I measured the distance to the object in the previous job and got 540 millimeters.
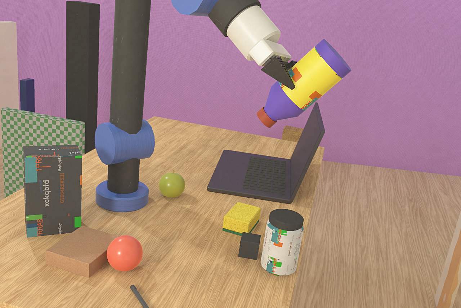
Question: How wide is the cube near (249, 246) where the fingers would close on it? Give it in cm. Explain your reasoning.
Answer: Distance from the camera: about 91.9 cm
Edge pixels: (240, 244), (258, 247)
Size in the image = sqrt((258 - 240)^2 + (247 - 244)^2) = 18 px
Focal length: about 470 px
Physical size = distance from the camera * size in the image / focal length = 91.9 * 18 / 470 = 3.5 cm
